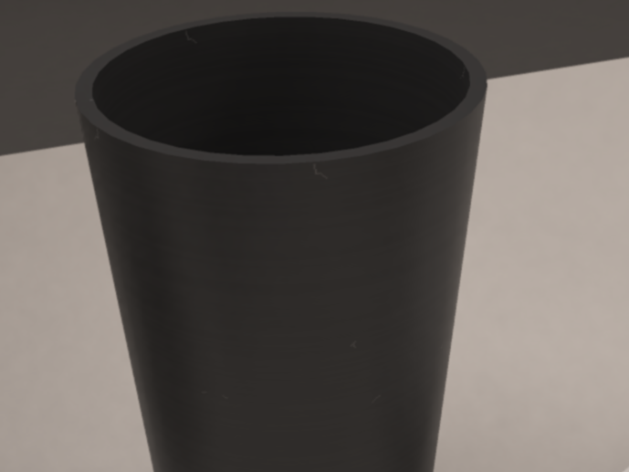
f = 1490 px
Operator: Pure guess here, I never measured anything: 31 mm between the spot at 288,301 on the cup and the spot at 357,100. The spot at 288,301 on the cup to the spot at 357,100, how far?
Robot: The straight-line distance between the spot at 288,301 on the cup and the spot at 357,100 is 65 mm.
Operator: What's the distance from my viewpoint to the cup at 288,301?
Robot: The depth of the cup at 288,301 is 247 mm.
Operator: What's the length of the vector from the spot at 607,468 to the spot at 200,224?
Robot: The straight-line distance between the spot at 607,468 and the spot at 200,224 is 147 mm.
